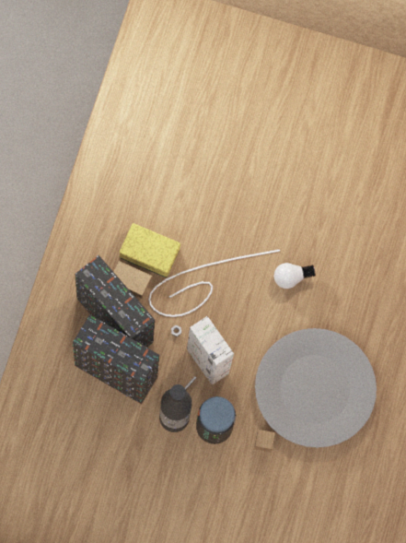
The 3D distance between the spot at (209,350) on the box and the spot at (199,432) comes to 0.2 meters.
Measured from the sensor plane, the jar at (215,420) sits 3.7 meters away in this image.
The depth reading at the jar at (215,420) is 3.7 meters.
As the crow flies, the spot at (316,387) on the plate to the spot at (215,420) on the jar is 0.3 meters.
